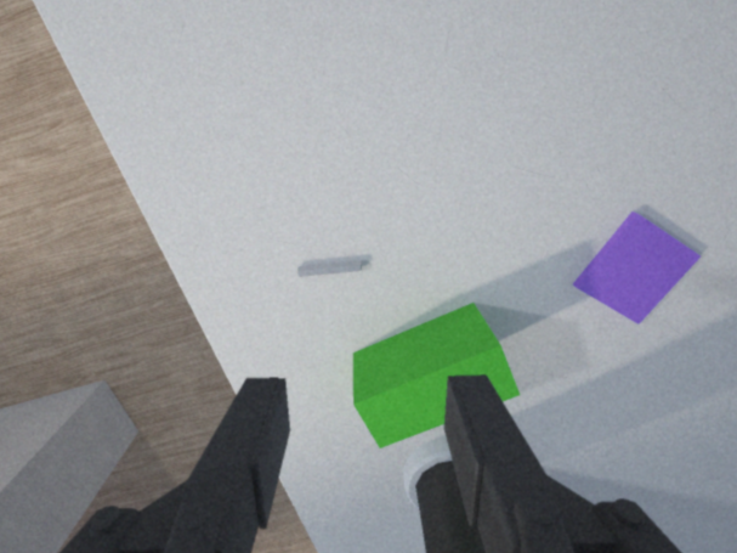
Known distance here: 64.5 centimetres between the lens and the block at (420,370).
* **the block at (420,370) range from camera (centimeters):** 64.5
